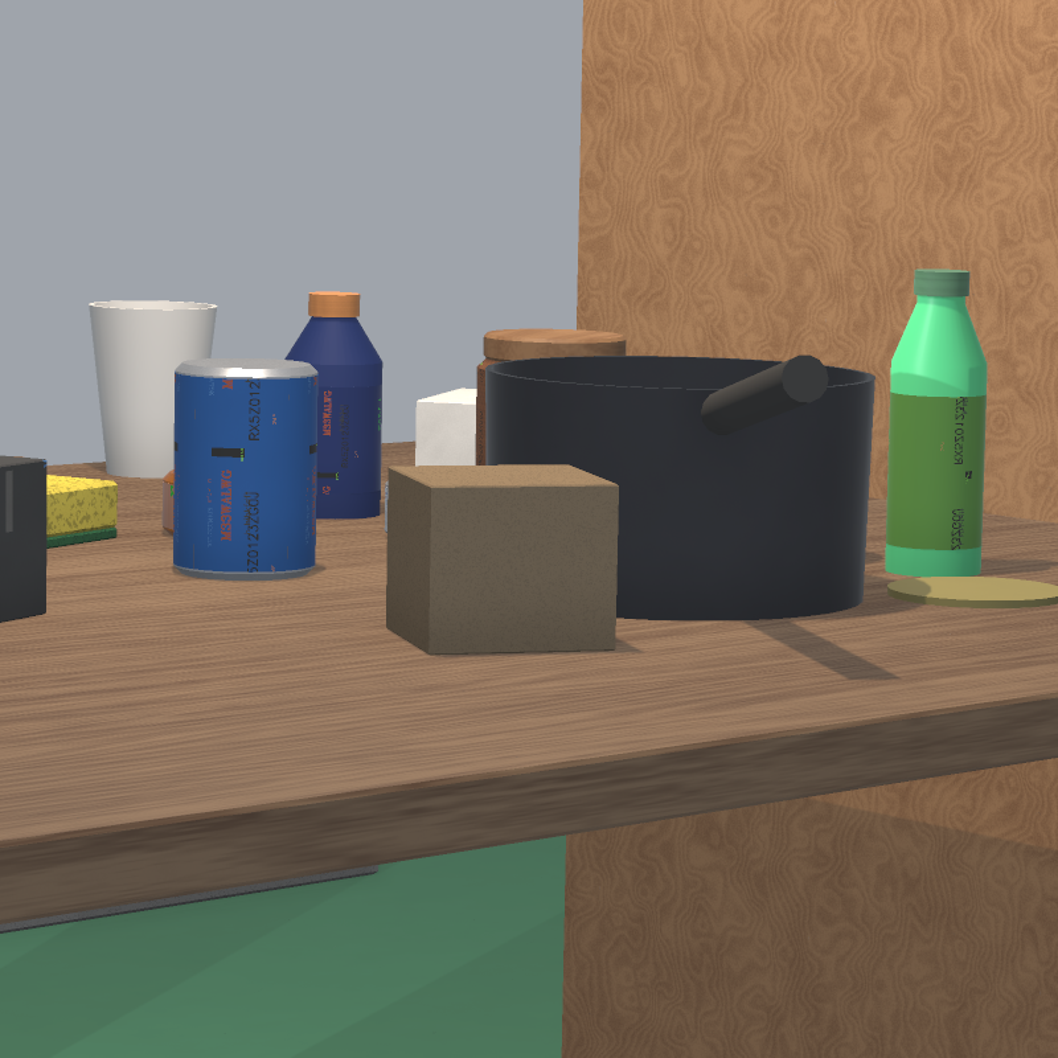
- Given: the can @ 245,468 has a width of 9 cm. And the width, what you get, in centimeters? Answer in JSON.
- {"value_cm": 9}
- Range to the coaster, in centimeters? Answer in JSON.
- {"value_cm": 269}
